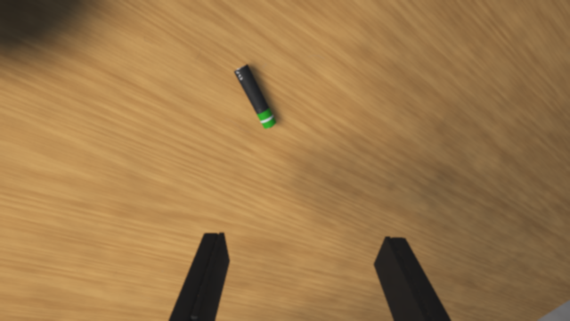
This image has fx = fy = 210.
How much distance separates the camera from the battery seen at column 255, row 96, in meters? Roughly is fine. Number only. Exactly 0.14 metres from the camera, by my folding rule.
0.14
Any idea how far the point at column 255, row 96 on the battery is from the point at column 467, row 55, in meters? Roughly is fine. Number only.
0.16
